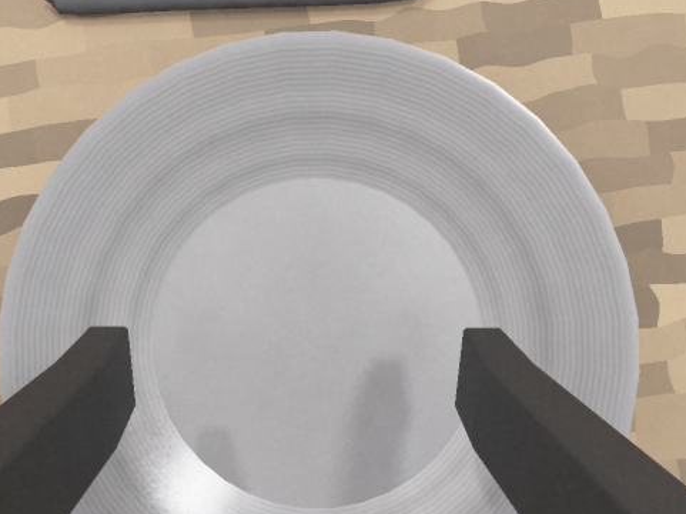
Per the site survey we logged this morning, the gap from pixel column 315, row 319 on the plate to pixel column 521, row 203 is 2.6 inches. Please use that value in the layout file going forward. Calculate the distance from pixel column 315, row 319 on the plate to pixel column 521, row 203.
It comes to 2.6 inches.
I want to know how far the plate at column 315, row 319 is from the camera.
7 inches.
